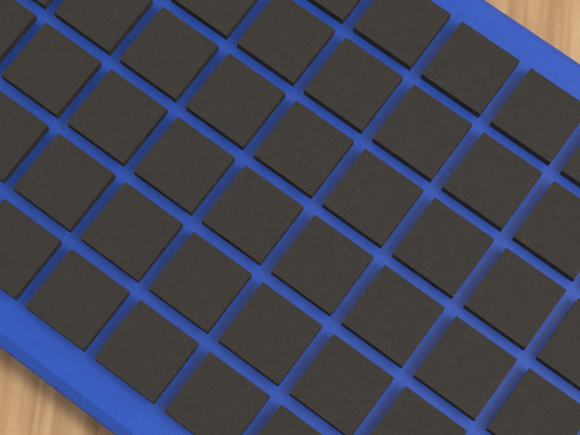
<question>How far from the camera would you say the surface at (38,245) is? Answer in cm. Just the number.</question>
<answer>35.4</answer>
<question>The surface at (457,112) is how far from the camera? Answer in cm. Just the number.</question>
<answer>36.6</answer>
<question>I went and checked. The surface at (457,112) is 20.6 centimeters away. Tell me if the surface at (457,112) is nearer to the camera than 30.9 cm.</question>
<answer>yes</answer>
